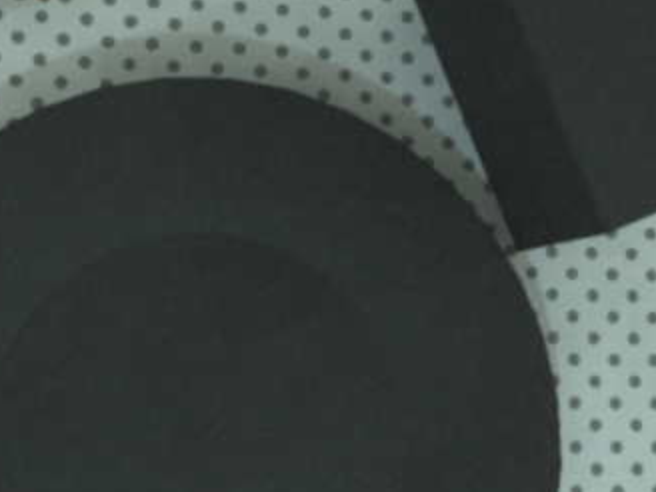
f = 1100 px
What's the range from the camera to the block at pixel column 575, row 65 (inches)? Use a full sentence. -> The camera sees the block at pixel column 575, row 65 at a depth of 14.1 inches.
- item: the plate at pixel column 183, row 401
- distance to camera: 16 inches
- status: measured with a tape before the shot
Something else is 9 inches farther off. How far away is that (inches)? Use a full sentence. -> It works out to 25 inches.
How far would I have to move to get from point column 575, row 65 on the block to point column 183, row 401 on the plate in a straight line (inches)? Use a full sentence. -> Going straight from point column 575, row 65 on the block to point column 183, row 401 on the plate covers 7.2 inches.
